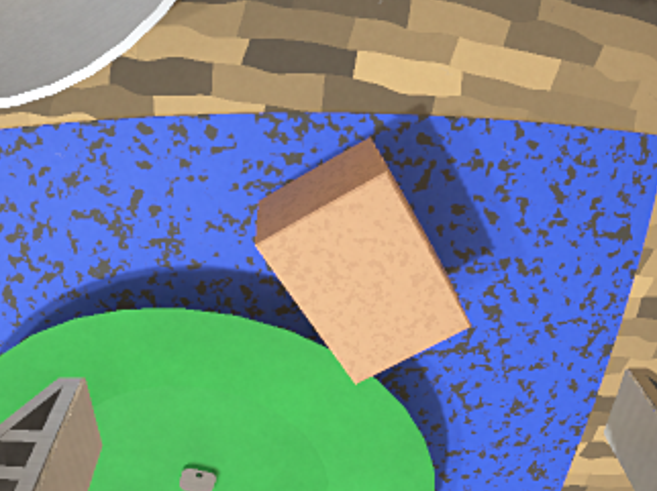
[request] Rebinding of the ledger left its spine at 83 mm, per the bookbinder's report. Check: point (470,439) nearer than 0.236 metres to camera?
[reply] No
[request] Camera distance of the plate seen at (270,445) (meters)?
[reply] Depth: 0.304 metres.
